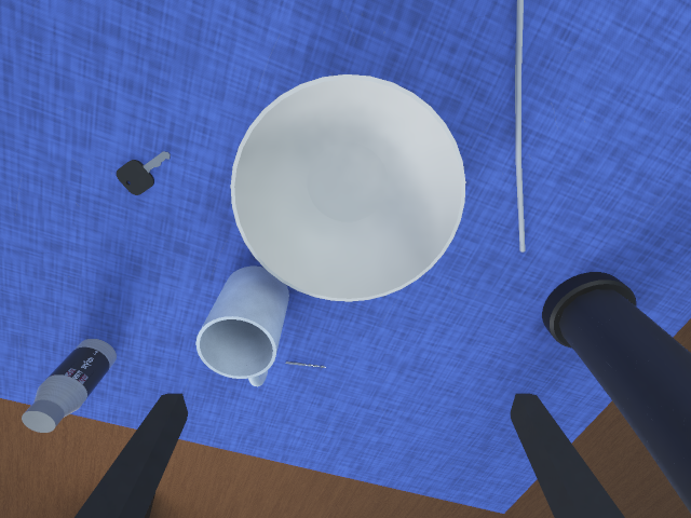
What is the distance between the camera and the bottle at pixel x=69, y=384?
38.1 centimeters
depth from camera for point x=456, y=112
32.9 centimeters
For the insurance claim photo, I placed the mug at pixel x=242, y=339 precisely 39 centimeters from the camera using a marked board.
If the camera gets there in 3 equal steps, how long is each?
13 centimeters
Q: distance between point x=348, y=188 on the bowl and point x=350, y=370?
22.9 centimeters
